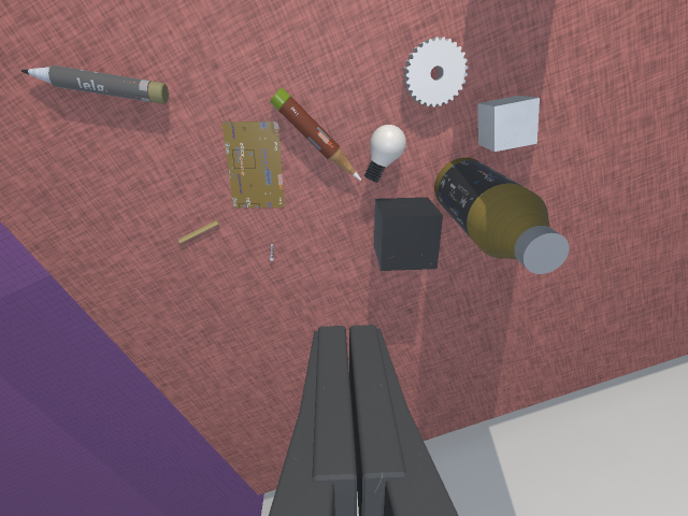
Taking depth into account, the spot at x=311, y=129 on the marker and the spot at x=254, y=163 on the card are 7.1 centimetres apart.
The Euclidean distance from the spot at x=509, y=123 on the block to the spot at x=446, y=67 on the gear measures 7.4 centimetres.
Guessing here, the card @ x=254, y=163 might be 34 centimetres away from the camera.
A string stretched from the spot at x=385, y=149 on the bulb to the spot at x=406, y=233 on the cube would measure 8.1 centimetres.
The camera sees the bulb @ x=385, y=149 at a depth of 33.9 centimetres.
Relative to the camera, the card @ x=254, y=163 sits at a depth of 37.1 centimetres.
